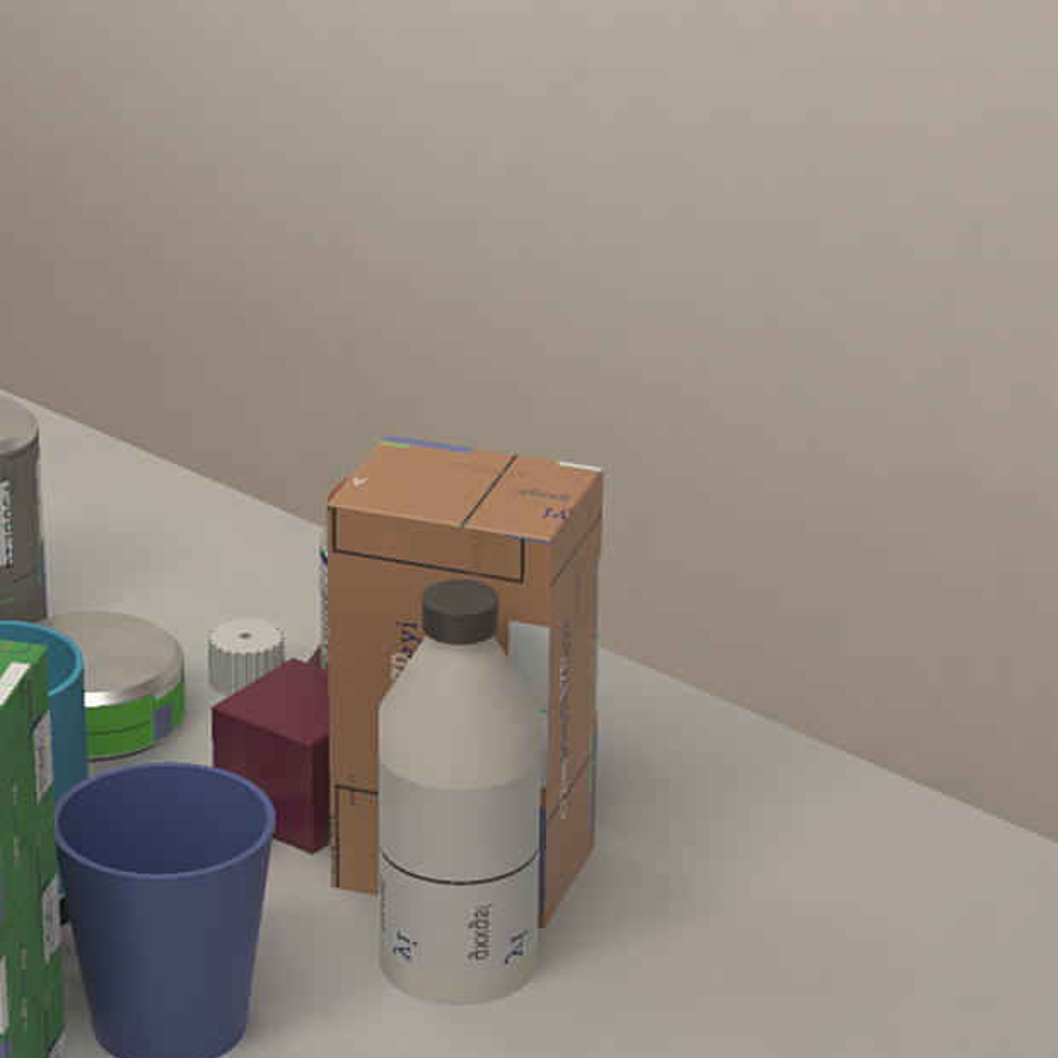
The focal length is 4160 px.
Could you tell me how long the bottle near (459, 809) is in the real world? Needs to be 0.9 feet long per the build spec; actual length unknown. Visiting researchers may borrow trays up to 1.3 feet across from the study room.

about 0.6 feet

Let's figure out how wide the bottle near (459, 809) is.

about 0.2 feet

